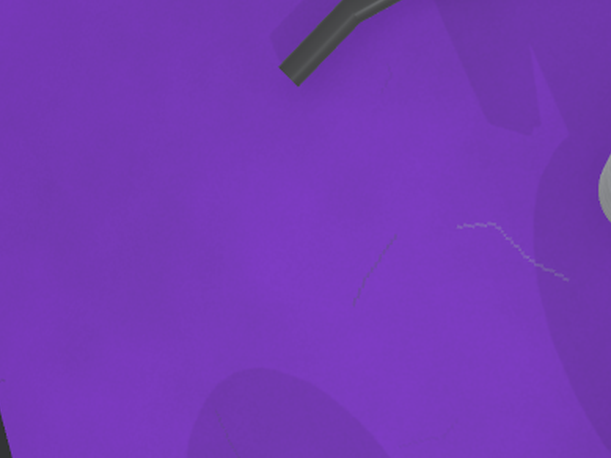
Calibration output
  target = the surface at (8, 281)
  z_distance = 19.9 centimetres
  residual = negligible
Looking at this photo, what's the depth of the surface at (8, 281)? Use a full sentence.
The camera is separated from the surface at (8, 281) by 19.9 centimetres.
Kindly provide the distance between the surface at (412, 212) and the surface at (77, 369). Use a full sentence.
The straight-line distance between the surface at (412, 212) and the surface at (77, 369) is 8.7 centimetres.
